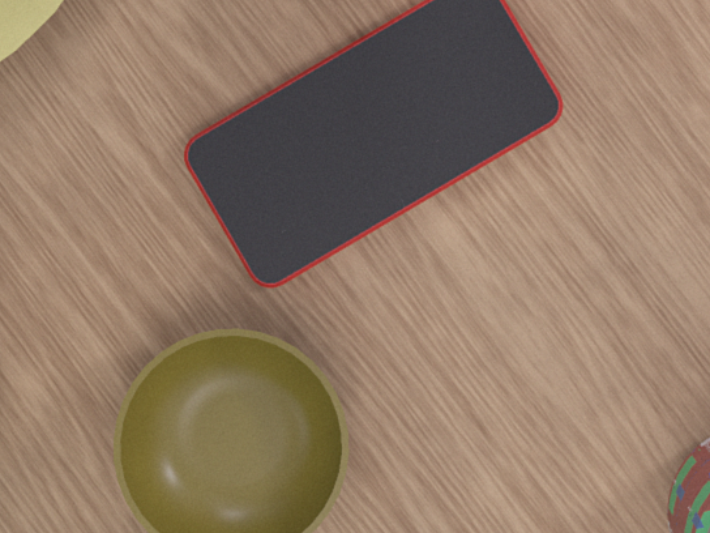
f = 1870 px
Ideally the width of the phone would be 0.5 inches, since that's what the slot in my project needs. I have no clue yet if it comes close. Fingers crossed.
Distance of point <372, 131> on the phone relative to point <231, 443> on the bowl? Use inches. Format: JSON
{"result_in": 5.9}
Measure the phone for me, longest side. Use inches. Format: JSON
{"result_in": 6.2}
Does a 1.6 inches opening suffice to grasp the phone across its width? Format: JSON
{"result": false}
